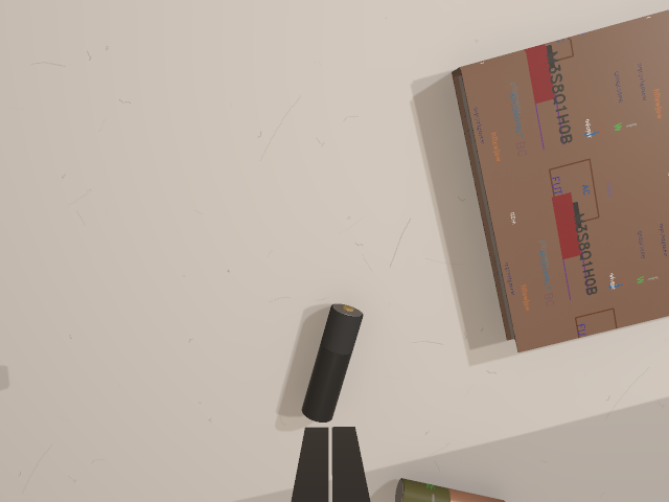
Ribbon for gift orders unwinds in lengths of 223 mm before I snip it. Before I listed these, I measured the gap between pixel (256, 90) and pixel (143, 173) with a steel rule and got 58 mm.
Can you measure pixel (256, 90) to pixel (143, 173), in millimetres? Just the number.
58
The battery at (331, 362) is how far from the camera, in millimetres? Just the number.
213
